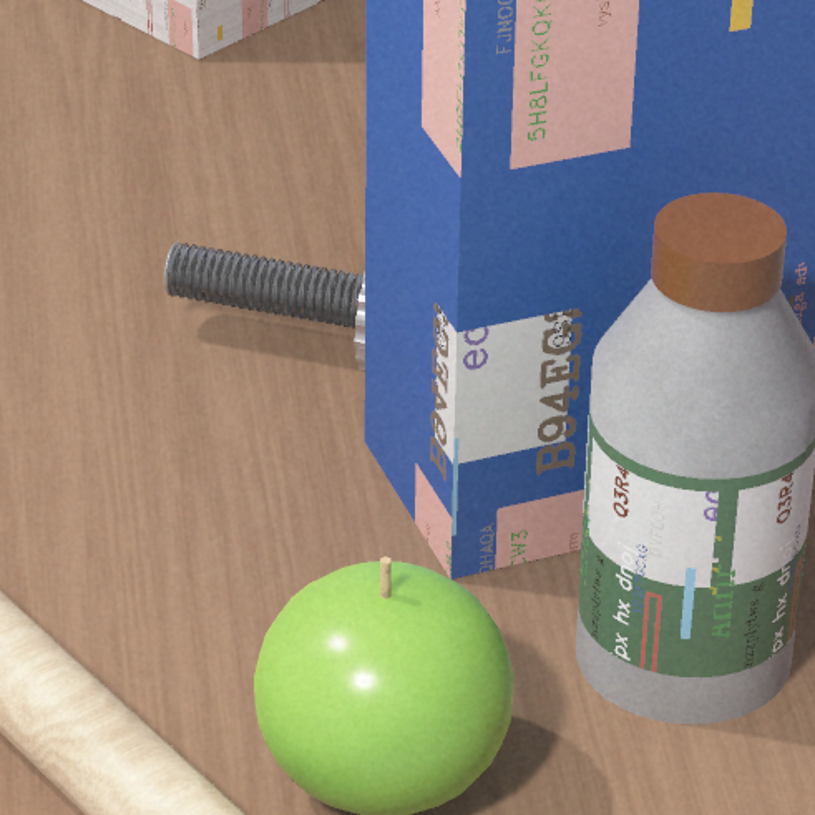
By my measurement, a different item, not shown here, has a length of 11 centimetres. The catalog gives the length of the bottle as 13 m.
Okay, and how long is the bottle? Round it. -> About 13 centimetres, going by the photo. Is 13 m a typo?
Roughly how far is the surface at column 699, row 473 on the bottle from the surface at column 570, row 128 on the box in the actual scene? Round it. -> 9 centimetres
